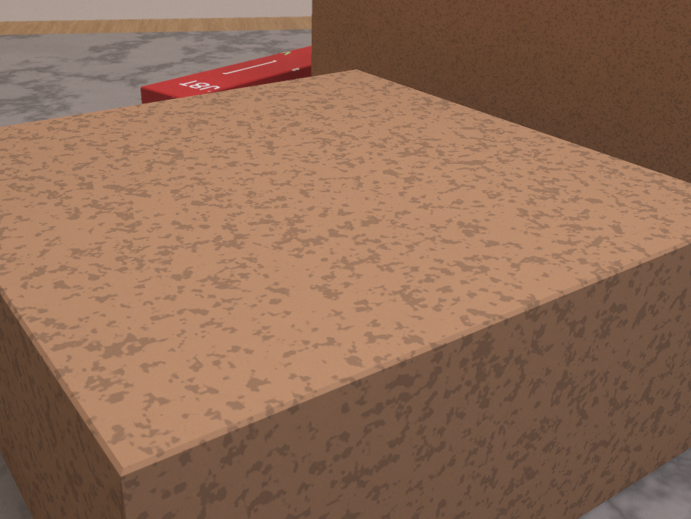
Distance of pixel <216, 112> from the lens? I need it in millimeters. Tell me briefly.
296 millimeters from the camera.
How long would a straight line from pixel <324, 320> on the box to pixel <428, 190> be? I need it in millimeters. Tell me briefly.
About 79 millimeters.
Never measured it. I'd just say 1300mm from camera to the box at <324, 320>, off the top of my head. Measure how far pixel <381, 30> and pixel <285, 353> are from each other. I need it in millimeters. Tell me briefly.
I get 271 millimeters.
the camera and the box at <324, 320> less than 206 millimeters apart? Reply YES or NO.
YES
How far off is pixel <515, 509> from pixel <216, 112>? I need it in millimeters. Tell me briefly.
Close to 176 millimeters.
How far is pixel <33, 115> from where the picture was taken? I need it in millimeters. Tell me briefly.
Roughly 564 millimeters.
